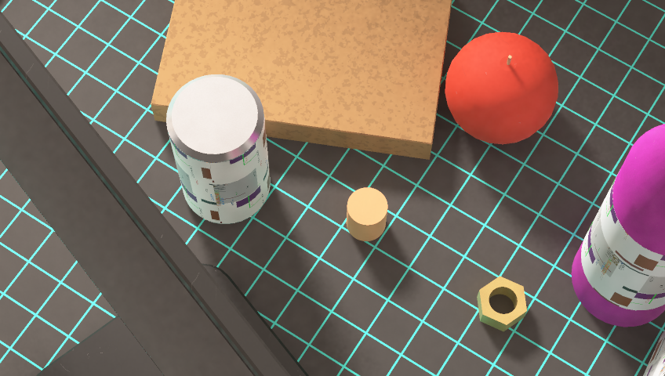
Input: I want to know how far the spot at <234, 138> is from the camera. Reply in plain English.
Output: Estimated at 88.4 centimeters.
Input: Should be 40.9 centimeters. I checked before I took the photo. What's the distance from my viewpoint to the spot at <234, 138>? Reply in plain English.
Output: You said it's 40.9 centimeters.
